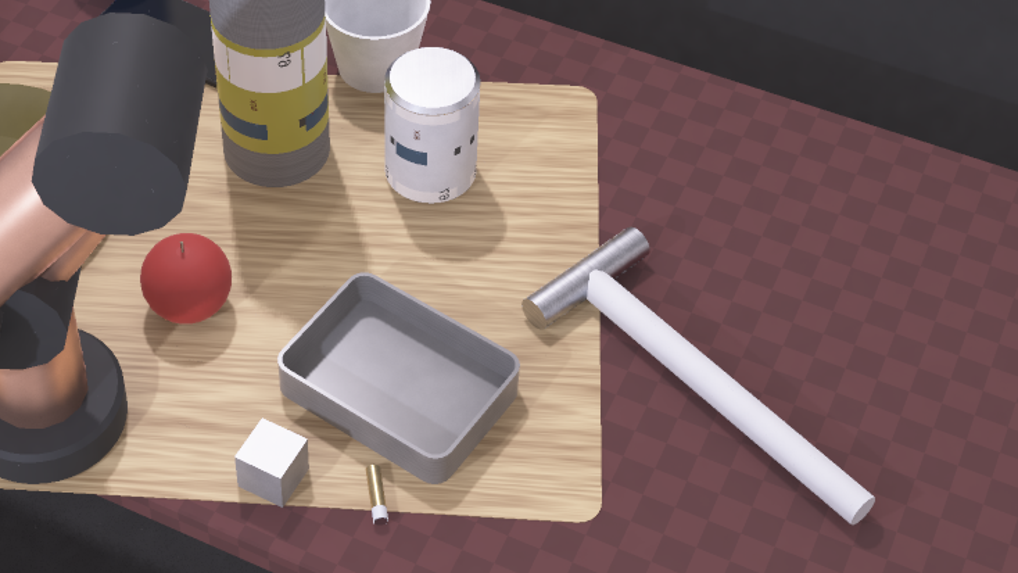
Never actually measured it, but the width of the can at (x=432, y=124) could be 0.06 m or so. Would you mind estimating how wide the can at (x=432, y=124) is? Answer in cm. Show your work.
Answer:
Distance from the camera ≈ 148.2 cm
Edge pixels: (384, 125), (477, 125)
Apparent size = 477 - 384 = 93 px
Focal length ≈ 1910 px
Real size = distance from the camera × apparent size / focal length = 148.2 × 93 / 1910 = 7.2 cm
